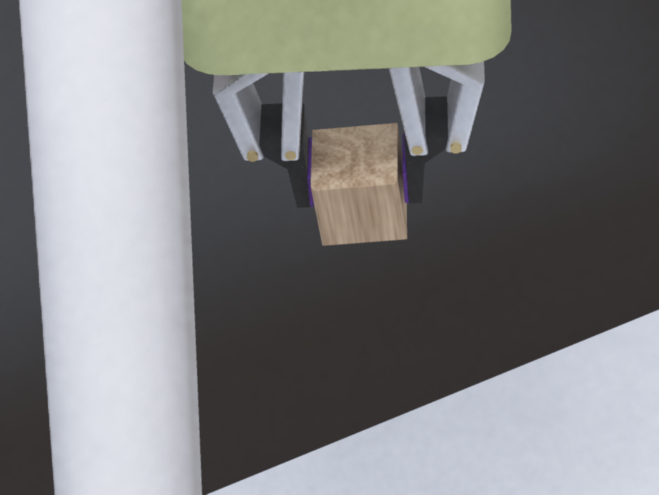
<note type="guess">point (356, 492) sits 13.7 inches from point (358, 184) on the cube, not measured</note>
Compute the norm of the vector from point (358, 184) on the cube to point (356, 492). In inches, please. 12 inches.
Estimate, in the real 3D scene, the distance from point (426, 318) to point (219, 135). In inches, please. 8.3 inches.
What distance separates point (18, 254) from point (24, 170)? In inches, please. 1.8 inches.
